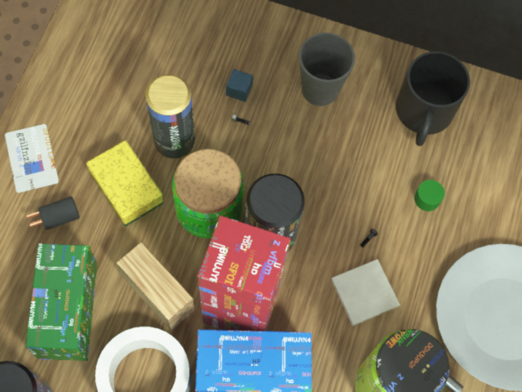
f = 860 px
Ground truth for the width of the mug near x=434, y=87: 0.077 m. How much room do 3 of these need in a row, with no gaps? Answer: 0.231 m.
